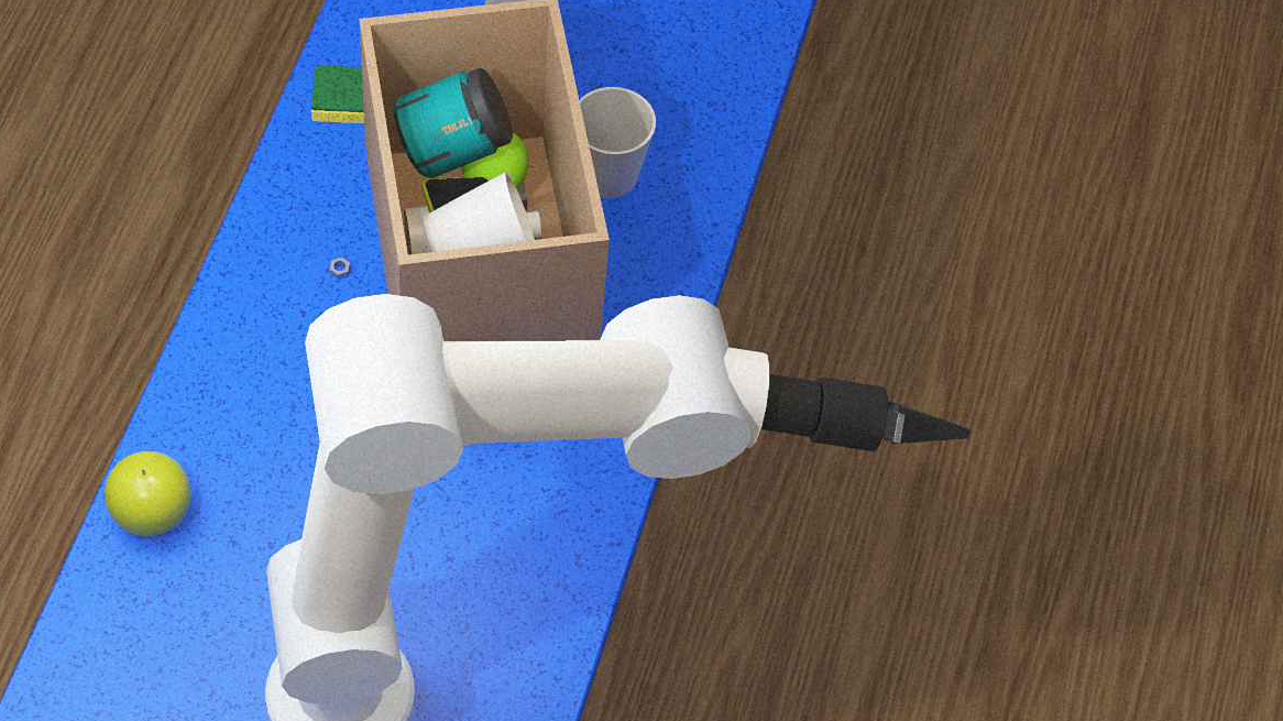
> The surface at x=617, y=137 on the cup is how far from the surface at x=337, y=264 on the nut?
0.33 m.
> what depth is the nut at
2.67 m.
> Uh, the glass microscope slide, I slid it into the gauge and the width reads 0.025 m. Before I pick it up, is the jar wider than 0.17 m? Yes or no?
No.
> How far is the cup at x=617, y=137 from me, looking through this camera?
2.74 m.
